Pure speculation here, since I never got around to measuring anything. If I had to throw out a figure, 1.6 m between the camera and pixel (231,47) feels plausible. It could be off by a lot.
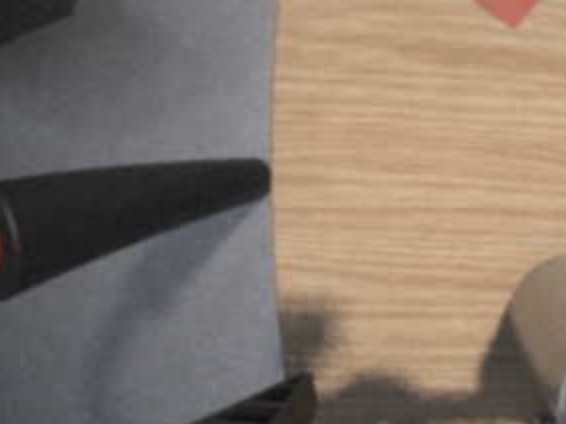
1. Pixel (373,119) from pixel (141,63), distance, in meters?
0.868 m
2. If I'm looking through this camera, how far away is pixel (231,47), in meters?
0.861 m
